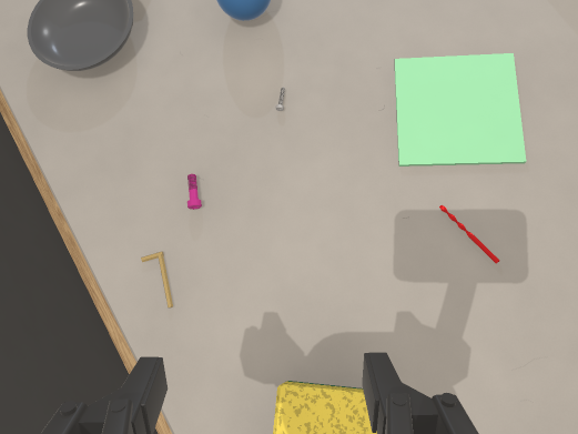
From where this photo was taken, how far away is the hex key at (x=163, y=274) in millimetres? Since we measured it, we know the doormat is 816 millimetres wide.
Approximately 291 millimetres.
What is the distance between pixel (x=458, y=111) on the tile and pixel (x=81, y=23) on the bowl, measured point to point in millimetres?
Approximately 289 millimetres.
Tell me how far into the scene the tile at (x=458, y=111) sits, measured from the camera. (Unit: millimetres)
Approximately 300 millimetres.
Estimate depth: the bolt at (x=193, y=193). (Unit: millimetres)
Approximately 300 millimetres.
